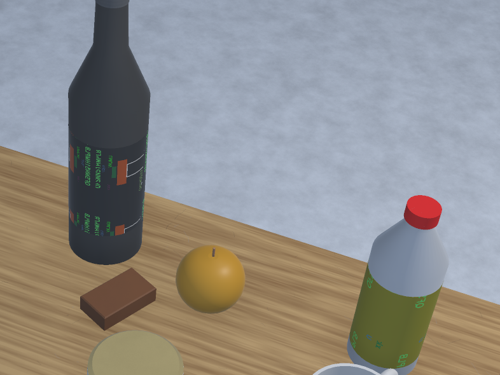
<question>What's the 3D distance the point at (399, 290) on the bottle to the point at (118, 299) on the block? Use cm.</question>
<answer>My estimate is 27.1 centimeters.</answer>
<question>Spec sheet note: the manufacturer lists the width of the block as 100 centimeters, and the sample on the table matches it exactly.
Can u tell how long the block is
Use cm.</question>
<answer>About 6.7 centimeters, I think.</answer>
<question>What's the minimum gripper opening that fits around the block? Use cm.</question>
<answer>About 4.1 centimeters, going by the photo. Is 100 centimeters a typo?</answer>
